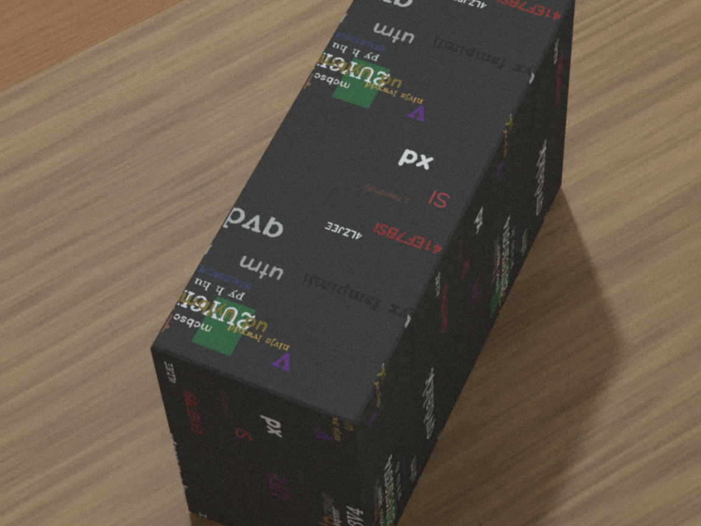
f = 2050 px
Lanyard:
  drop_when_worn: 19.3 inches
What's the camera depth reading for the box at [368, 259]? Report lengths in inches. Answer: 22 inches
